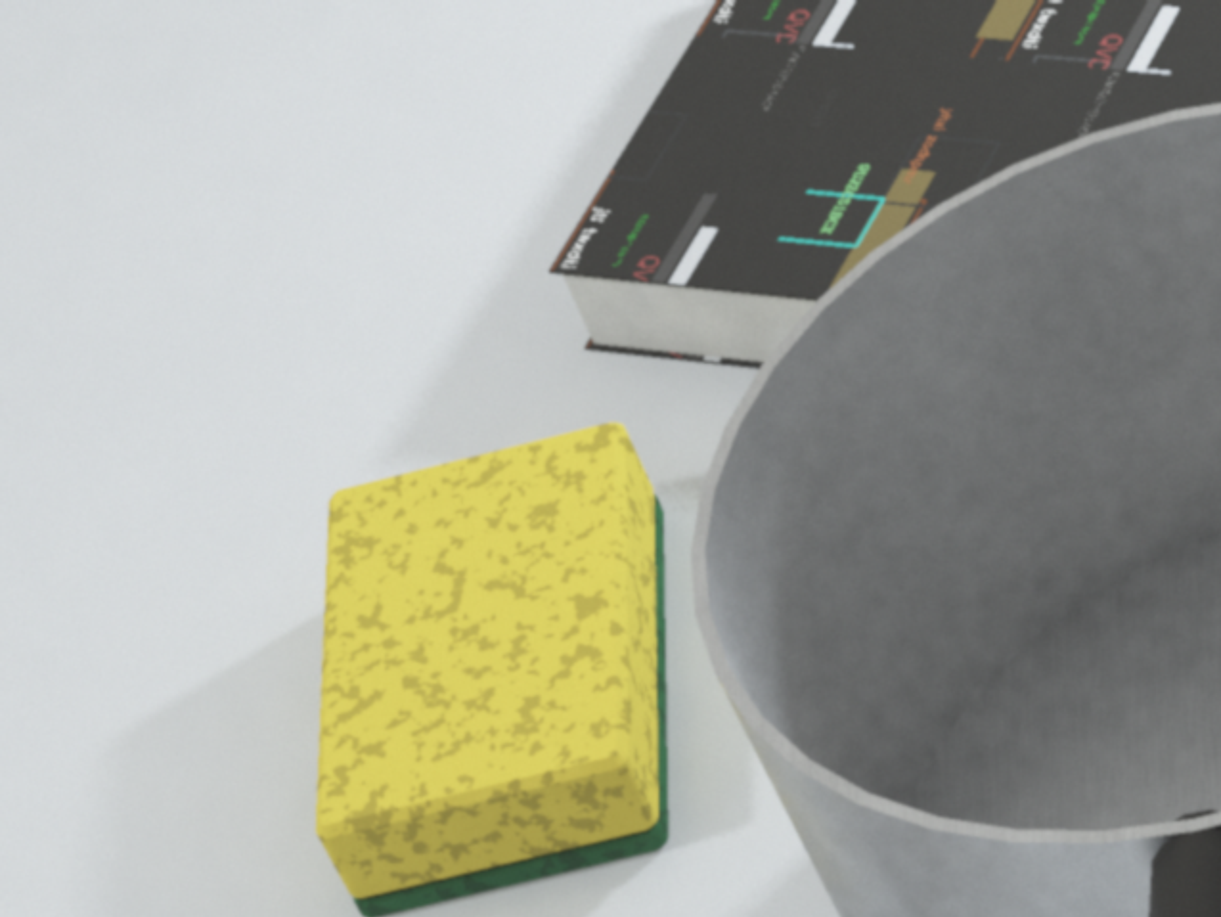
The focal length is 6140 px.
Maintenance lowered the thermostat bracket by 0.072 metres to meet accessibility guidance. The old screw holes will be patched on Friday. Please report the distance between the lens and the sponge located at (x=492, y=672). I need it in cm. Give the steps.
Real span ≈ 7.4 cm
Endpoints: (321, 673), (664, 668)
Span in the image = √((664 - 321)² + (673 - 668)²) = 343 px
Distance = focal length × real span / span in the image = 6140 × 7.4 / 343 = 132.5 cm
